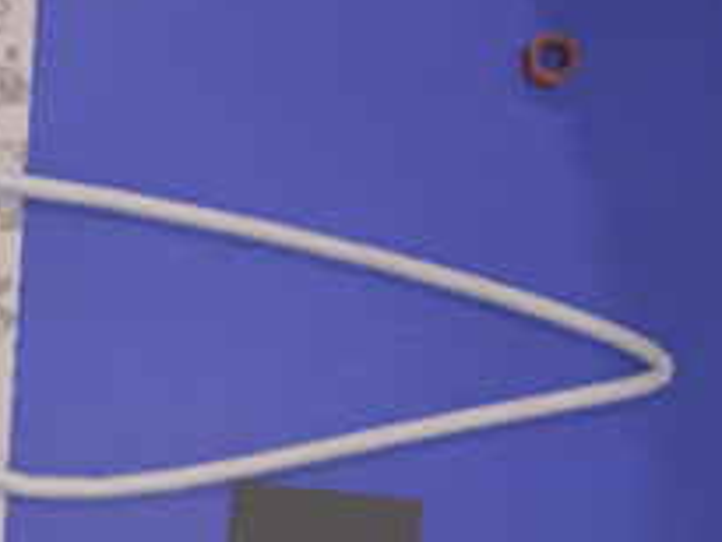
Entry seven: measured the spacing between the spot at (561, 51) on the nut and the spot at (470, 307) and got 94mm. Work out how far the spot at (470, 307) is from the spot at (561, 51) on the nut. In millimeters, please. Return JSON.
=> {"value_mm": 94}
